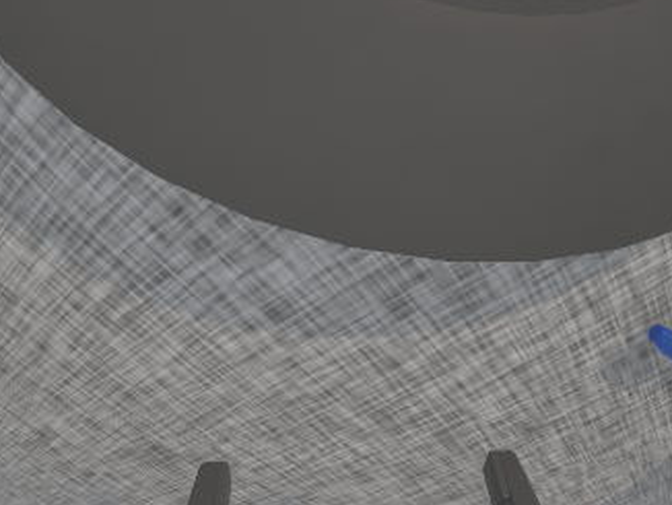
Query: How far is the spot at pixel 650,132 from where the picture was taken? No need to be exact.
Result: 9 cm
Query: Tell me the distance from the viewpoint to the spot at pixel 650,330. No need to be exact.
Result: 14 cm
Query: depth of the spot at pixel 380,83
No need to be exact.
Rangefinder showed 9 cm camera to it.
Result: 9 cm
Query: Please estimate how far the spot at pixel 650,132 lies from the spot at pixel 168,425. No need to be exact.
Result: 17 cm
